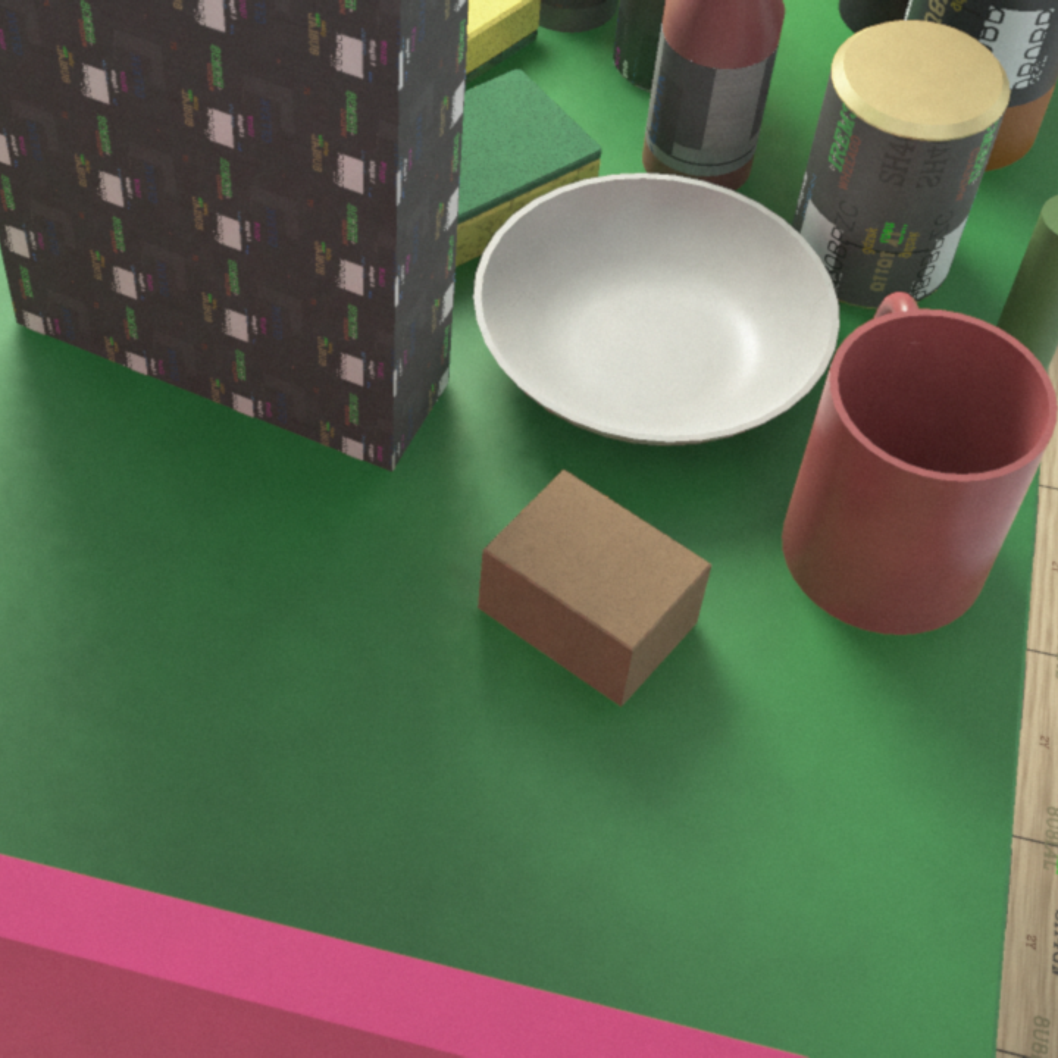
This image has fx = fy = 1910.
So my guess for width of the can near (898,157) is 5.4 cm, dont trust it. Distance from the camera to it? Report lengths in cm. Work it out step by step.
True size ≈ 7.2 cm
Edge pixels: (814, 137), (975, 191)
Size in the image = √((975 - 814)² + (191 - 137)²) = 170 px
Depth = focal length · true size / size in the image = 1910 · 7.2 / 170 = 80.9 cm
